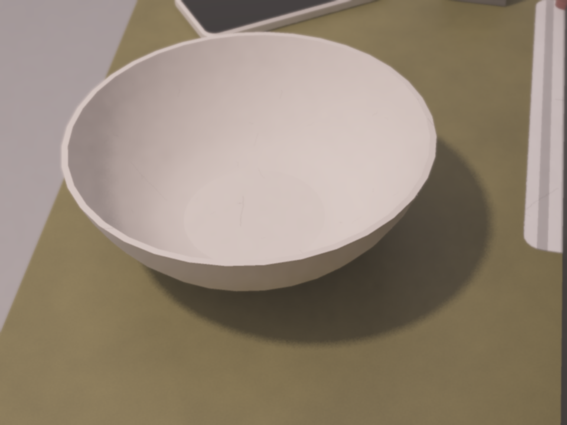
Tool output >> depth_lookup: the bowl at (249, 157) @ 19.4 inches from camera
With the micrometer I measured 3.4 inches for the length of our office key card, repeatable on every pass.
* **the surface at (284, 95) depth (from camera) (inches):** 19.5
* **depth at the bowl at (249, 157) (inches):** 19.4
